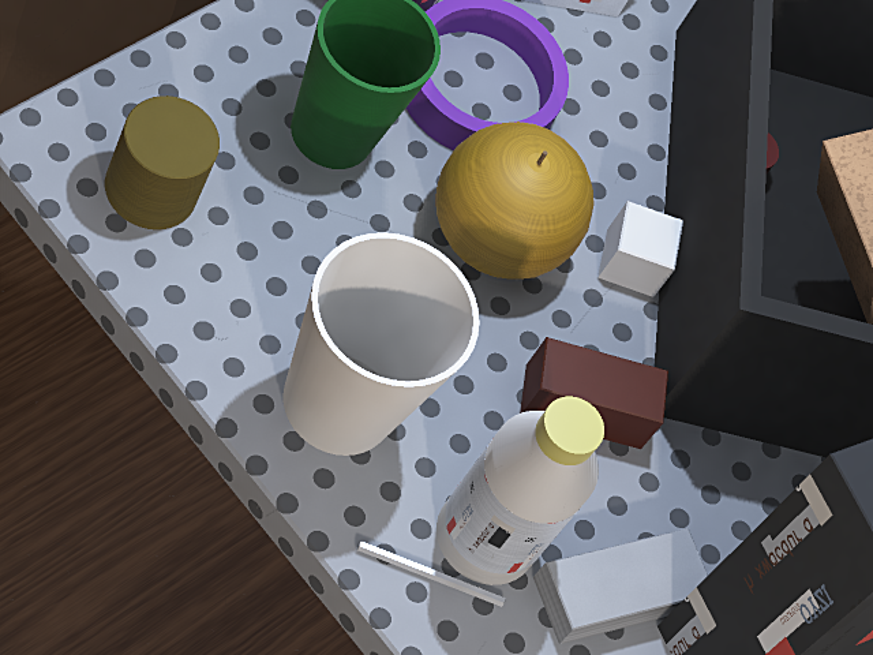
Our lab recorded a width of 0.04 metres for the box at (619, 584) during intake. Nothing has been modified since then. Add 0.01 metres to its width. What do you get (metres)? 0.05 metres.
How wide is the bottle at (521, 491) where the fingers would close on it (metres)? Roughly 0.05 metres.
